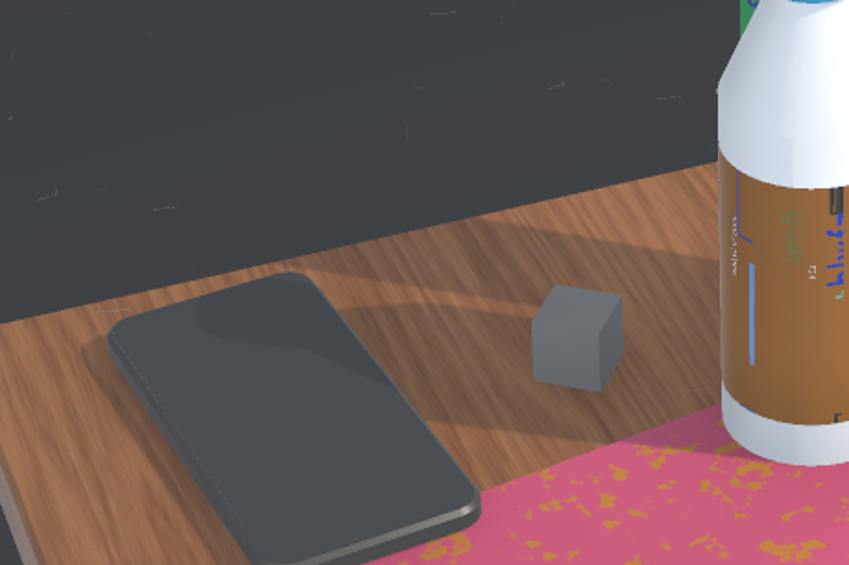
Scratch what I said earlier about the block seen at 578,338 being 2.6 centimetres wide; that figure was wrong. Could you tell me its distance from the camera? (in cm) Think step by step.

True span ≈ 3.0 cm
Endpoints: (532, 330), (622, 345)
Span in the image = √((622 - 532)² + (345 - 330)²) = 91 px
Focal length ≈ 3430 px
Depth = focal length · true span / span in the image = 3430 · 3.0 / 91 = 113.1 cm
